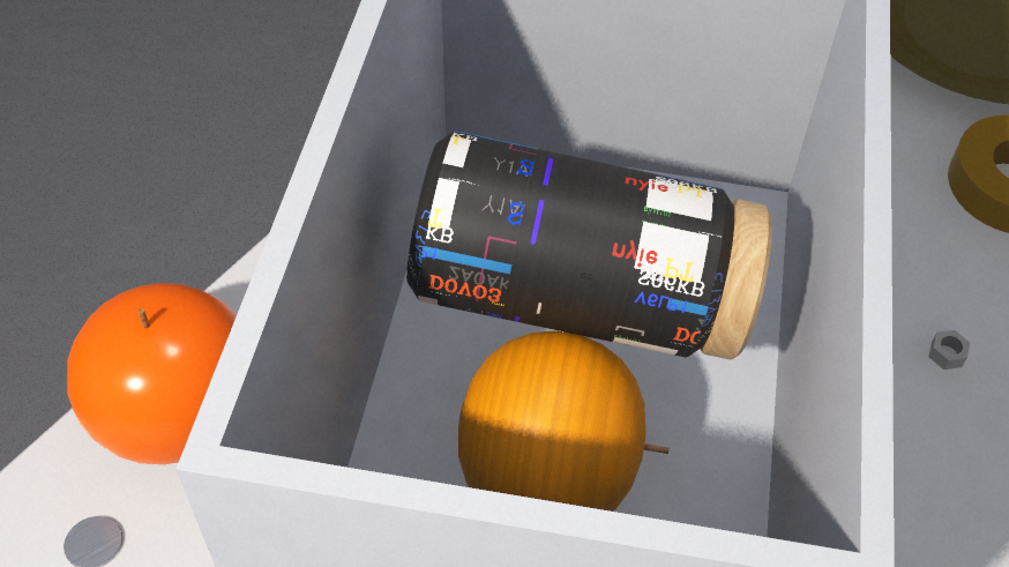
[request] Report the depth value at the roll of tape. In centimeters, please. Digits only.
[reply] 63.3
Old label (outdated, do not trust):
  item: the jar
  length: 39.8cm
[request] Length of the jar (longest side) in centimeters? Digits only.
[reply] 13.4
